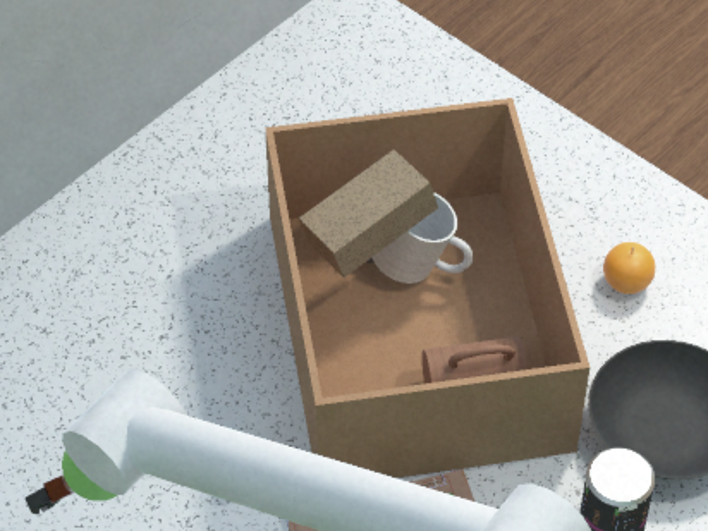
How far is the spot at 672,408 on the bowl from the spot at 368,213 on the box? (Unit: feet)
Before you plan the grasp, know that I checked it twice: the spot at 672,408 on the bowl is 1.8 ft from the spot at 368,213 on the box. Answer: 1.8 ft, going by the figure you gave.
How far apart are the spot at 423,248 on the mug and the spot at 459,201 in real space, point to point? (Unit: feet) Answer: I get 0.7 ft.
